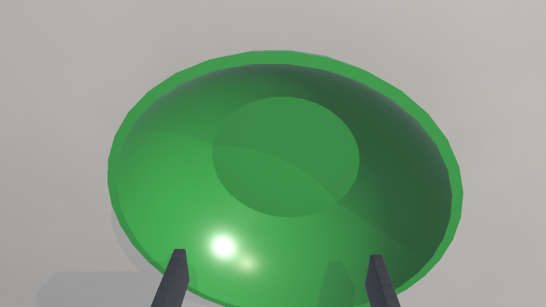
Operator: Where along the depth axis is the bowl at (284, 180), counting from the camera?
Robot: About 0.146m.
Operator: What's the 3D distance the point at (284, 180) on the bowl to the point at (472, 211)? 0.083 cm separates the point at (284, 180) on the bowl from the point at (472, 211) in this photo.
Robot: 0.083 cm can't be right. It looks like about 0.083m.
